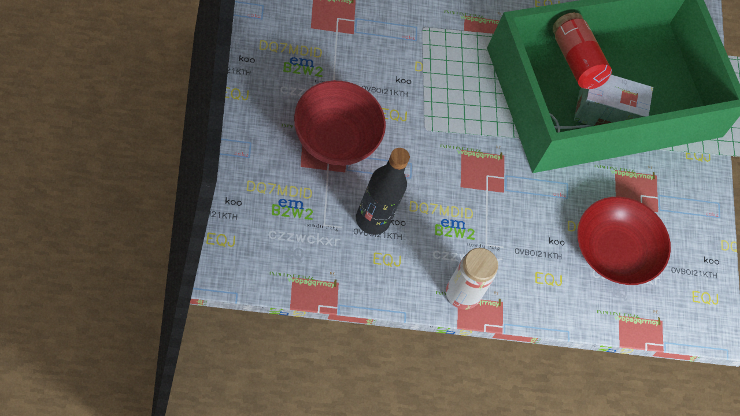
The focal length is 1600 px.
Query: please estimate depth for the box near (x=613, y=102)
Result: 279 cm
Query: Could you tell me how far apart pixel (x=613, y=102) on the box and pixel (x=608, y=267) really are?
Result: 29 cm
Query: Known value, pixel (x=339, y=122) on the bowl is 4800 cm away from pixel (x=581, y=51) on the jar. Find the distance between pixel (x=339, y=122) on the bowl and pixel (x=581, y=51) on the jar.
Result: 4800 cm can't be right. It looks like about 44 cm.
